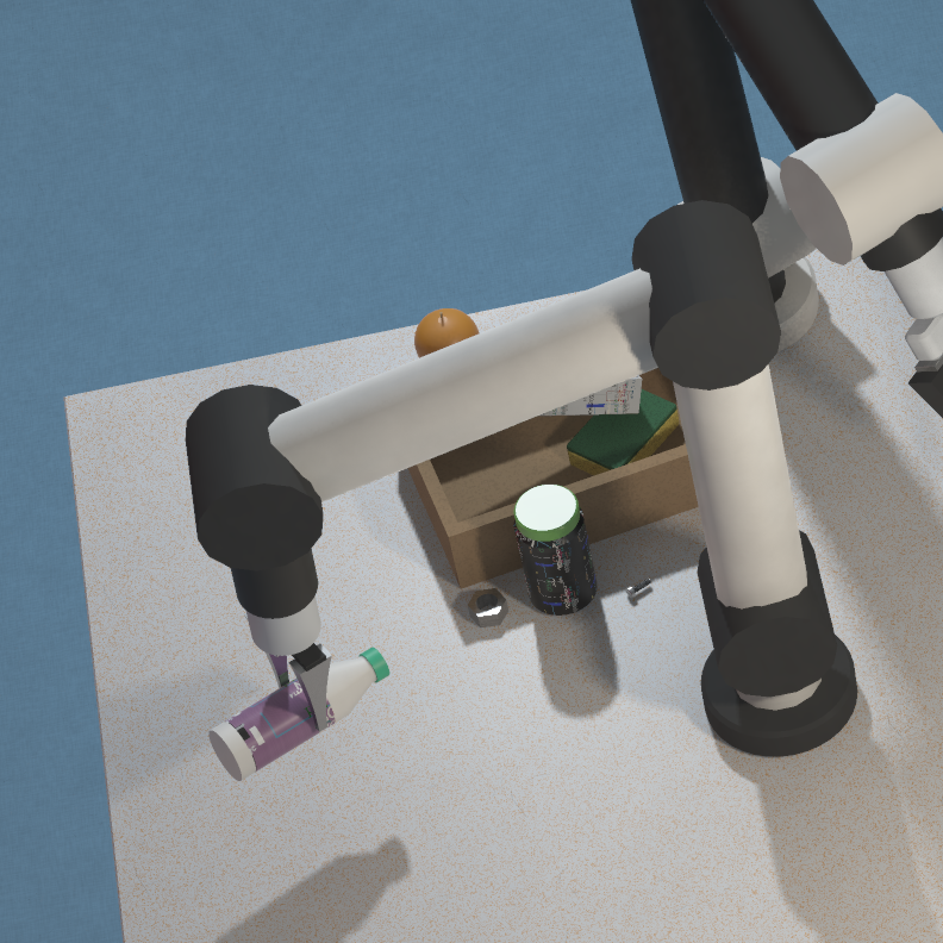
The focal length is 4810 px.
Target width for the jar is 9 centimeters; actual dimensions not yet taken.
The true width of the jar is 6 centimeters.
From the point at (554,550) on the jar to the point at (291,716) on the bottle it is 31 centimeters.
